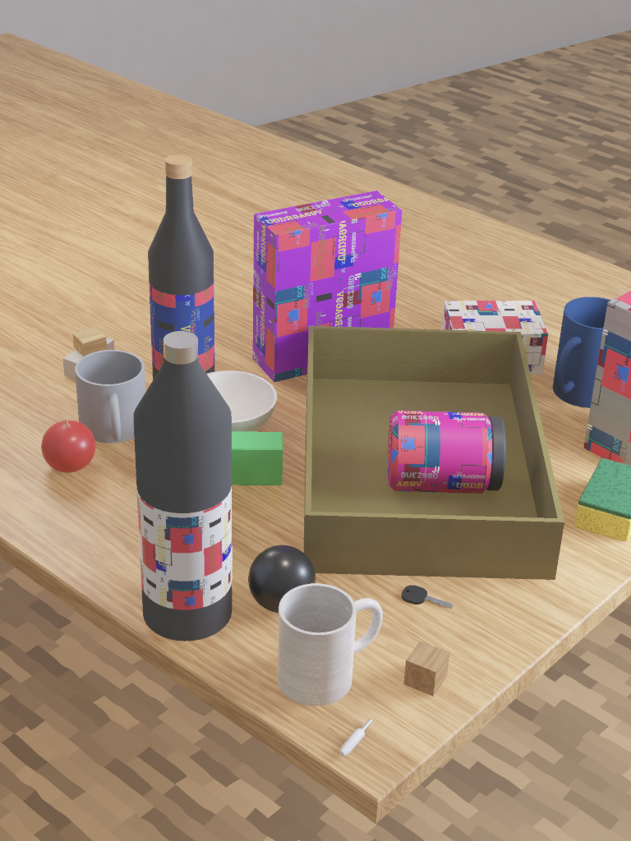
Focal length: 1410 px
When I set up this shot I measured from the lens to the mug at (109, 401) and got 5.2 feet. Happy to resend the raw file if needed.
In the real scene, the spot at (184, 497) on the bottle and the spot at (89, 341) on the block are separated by 1.7 feet, point to point.
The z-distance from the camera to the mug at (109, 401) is 5.2 feet.
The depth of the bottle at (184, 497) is 4.1 feet.
